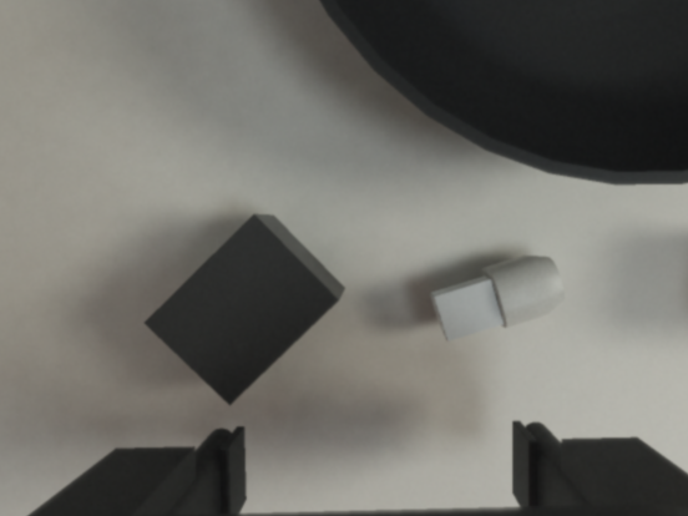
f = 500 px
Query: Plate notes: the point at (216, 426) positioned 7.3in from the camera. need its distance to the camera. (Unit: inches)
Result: 7.3in
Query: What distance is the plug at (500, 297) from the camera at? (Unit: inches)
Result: 6.1in
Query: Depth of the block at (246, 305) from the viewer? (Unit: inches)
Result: 6in
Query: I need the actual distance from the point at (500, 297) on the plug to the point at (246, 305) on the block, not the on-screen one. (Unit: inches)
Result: 3.1in
